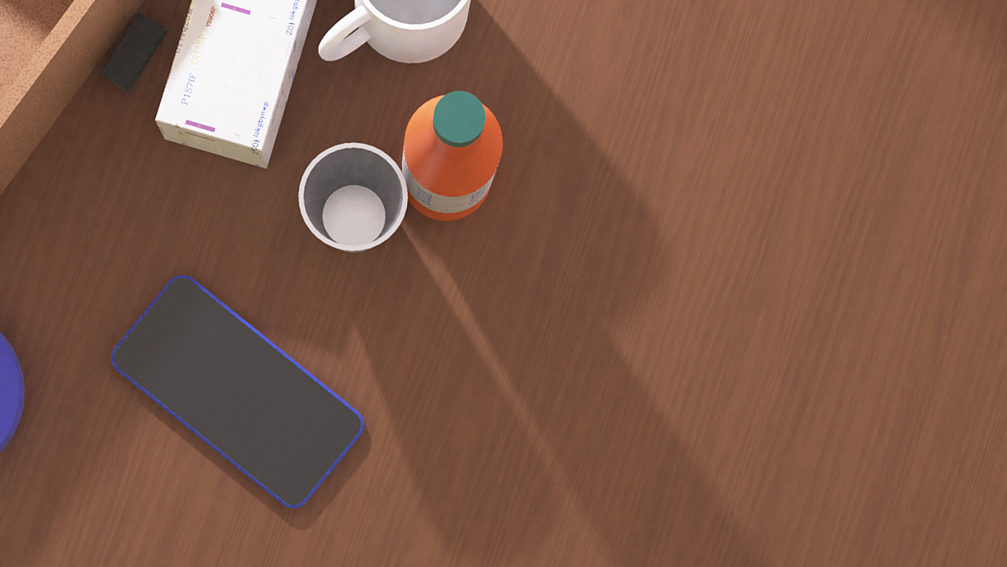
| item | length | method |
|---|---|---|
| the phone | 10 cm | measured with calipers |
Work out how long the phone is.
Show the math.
Actual size = 10.0 cm (given)
Answer: 10.0 cm
